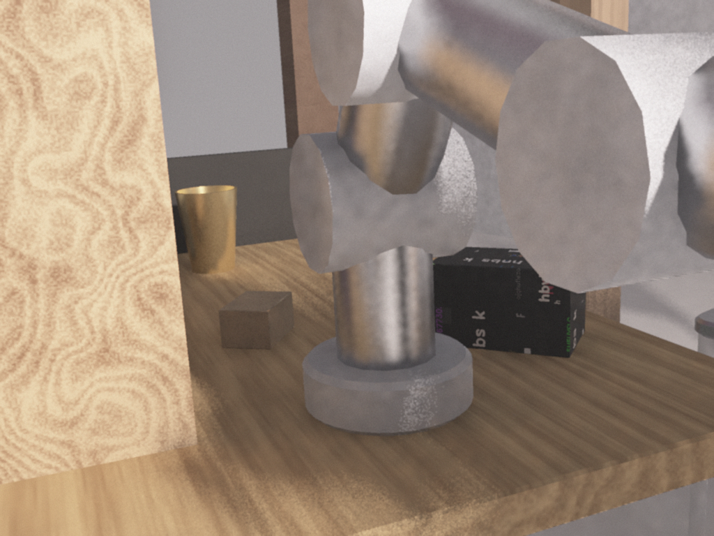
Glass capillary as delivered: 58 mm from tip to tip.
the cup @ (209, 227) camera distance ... 906 mm
